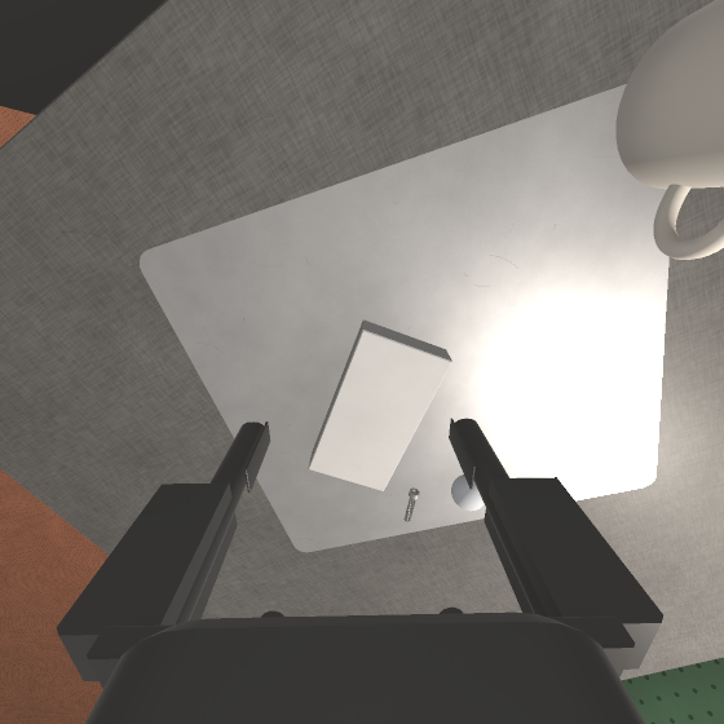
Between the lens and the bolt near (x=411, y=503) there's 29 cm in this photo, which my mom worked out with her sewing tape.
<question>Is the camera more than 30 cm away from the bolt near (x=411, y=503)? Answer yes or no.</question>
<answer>no</answer>
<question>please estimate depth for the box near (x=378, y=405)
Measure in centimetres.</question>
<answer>23 cm</answer>
